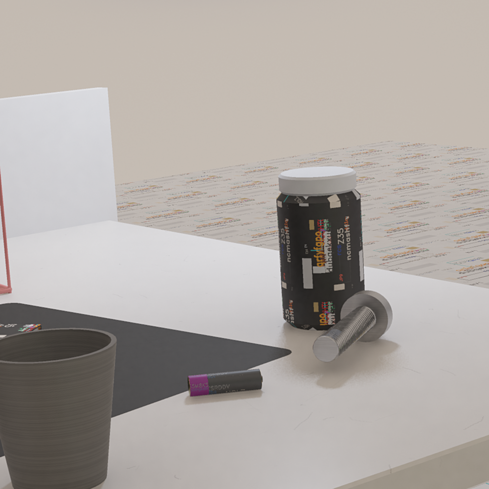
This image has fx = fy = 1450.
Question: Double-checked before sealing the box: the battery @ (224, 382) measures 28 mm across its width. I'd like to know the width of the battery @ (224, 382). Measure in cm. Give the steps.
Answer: Actual size ≈ 2.8 cm (your figure)
There's nothing to calculate: the width is 2.8 cm.
